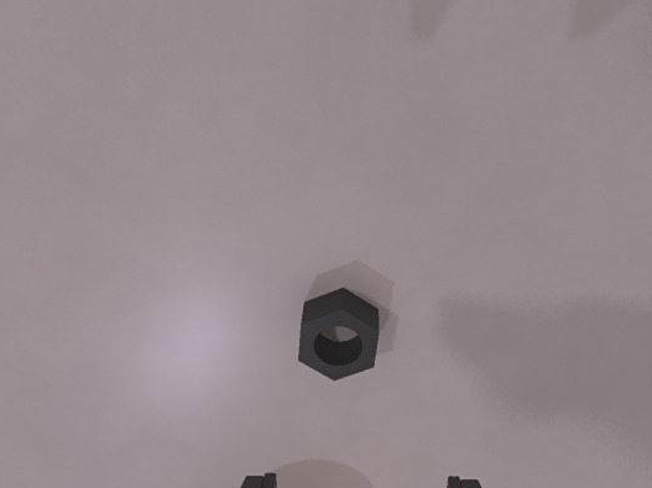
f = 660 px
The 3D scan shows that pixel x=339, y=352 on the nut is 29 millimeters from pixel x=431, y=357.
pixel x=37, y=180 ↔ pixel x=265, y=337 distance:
77 millimeters.
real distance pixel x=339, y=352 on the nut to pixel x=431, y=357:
29 millimeters.
